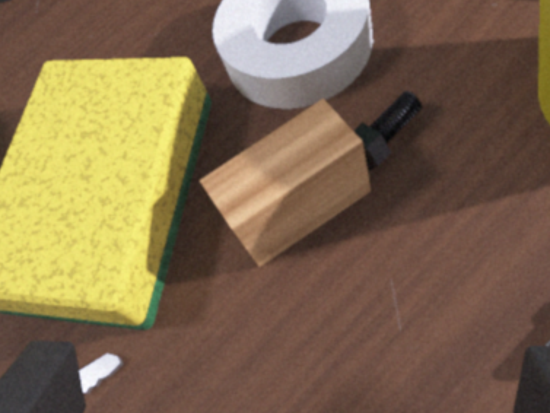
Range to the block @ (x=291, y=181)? around 0.178 m
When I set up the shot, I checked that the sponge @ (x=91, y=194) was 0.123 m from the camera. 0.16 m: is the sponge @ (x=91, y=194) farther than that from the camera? no
